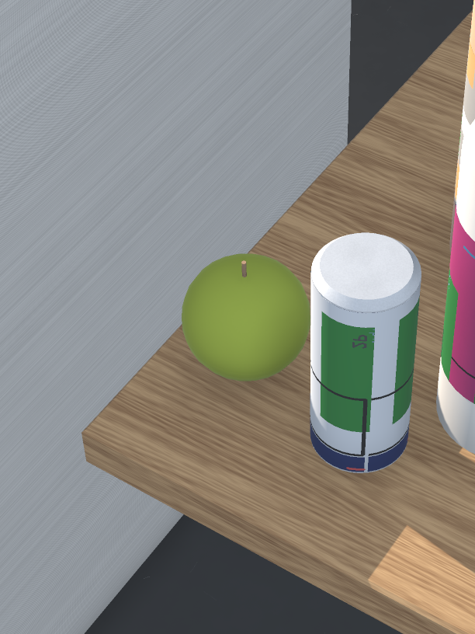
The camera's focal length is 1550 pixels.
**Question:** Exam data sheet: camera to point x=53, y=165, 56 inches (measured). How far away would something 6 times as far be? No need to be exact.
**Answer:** 336 inches

